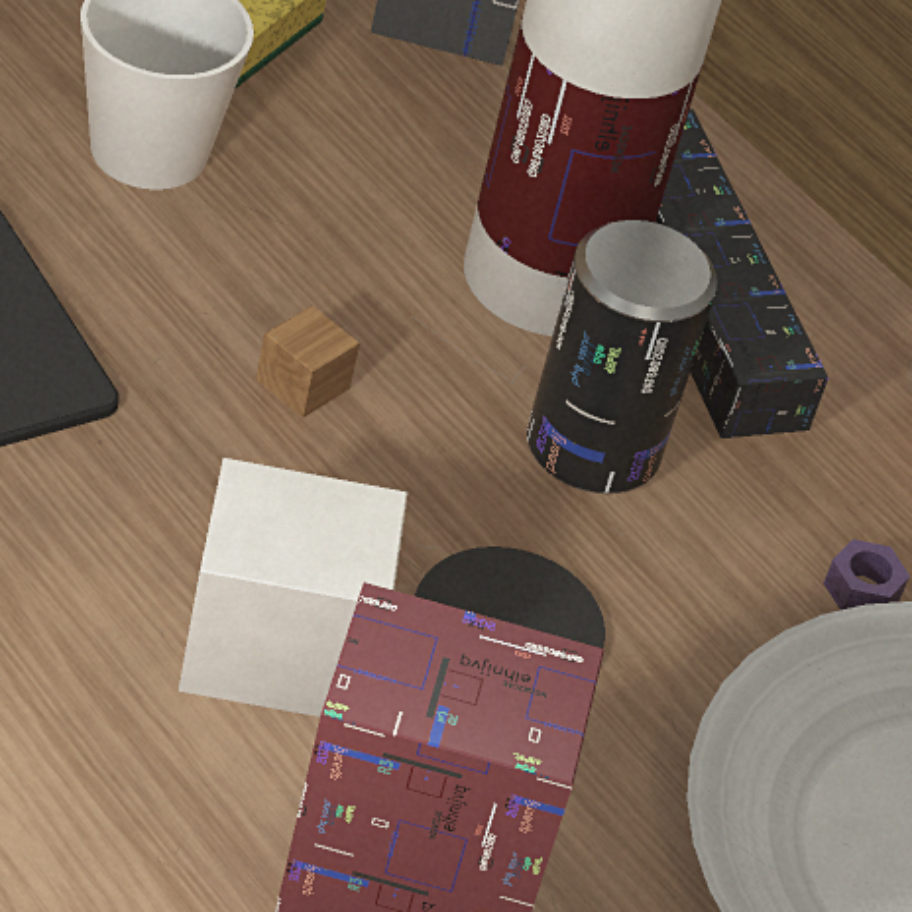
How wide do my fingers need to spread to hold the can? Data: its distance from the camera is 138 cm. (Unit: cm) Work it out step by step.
Depth ≈ 138.0 cm (from the question)
Opposite edges: (553, 335), (686, 378)
Size in the image = √((686 - 553)² + (378 - 335)²) = 140 px
Focal length ≈ 3040 px
Actual size = depth · size in the image / focal length = 138.0 · 140 / 3040 = 6.4 cm
